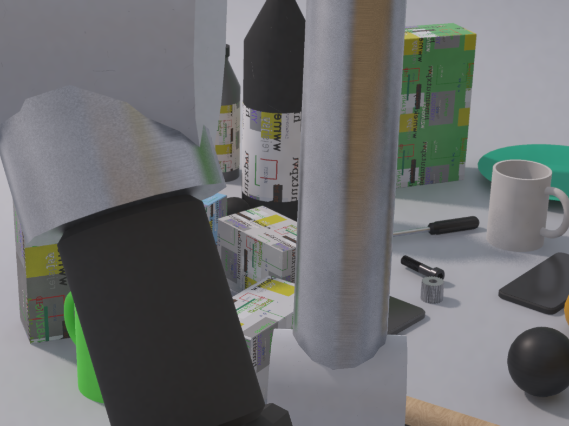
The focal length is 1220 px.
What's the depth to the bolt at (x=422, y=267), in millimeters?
1403 mm.
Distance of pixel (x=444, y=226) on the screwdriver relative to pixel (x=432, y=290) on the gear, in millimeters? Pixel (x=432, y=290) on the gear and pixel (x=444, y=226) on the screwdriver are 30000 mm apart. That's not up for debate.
That 30000 mm doesn't fit this picture. I'd estimate 196 mm.
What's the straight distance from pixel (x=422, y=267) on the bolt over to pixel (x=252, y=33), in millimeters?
345 mm.
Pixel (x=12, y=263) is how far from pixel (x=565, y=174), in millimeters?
788 mm.
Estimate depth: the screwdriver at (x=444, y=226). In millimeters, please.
1522 mm.
